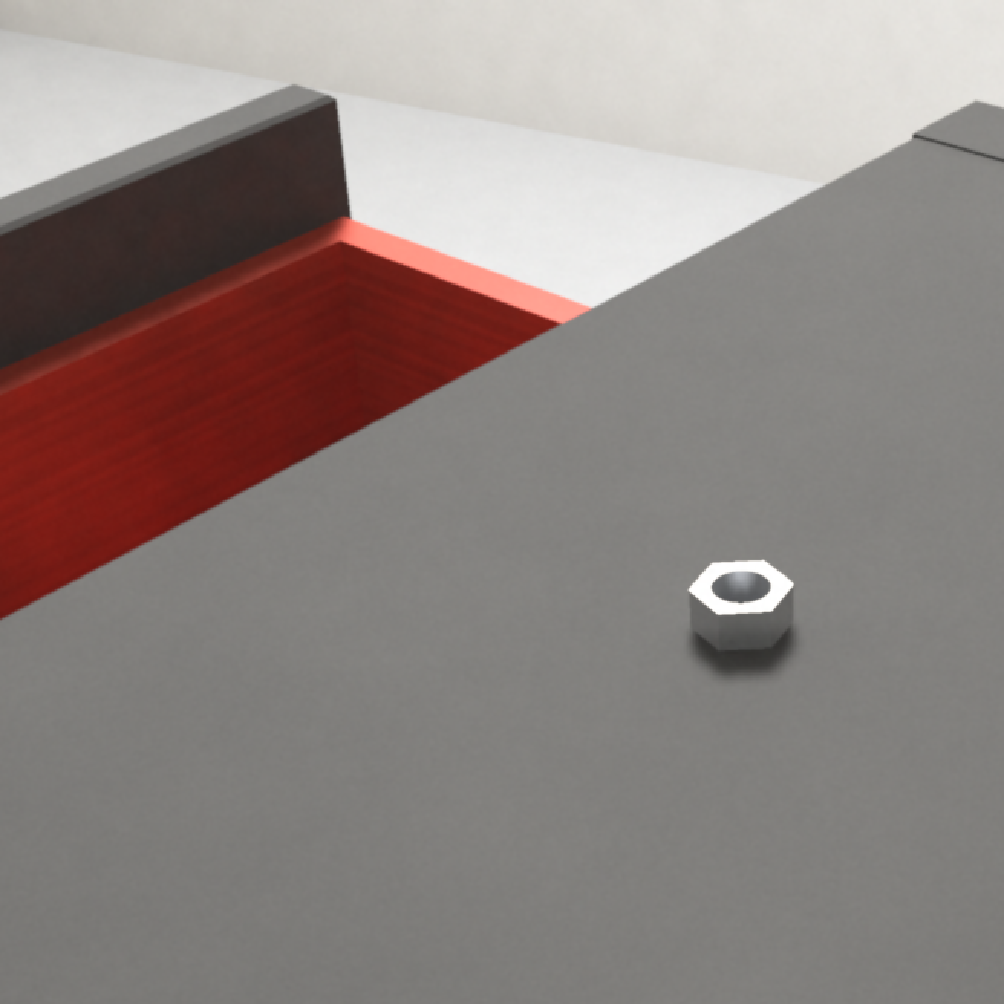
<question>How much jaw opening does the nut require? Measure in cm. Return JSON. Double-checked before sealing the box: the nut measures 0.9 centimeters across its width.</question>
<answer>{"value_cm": 0.9}</answer>
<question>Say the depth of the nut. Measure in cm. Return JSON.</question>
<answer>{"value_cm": 19.8}</answer>
